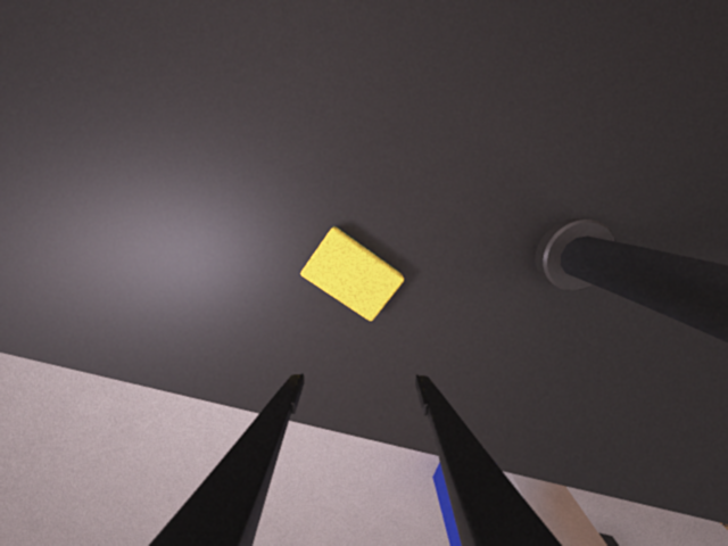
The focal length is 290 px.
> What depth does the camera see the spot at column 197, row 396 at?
I'd say 16.8 inches.
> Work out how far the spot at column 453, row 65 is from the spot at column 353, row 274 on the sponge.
My estimate is 10.1 inches.
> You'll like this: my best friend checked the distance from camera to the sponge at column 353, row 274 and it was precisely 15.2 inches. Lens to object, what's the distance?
15.2 inches, going by the figure you gave.
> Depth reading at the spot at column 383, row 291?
It's 15.5 inches away.
